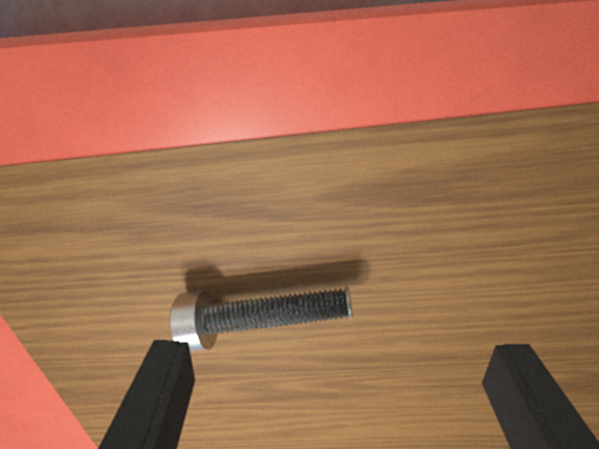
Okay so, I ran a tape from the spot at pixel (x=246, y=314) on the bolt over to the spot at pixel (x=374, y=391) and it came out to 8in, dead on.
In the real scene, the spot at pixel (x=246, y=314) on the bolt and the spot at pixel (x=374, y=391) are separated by 8in, point to point.
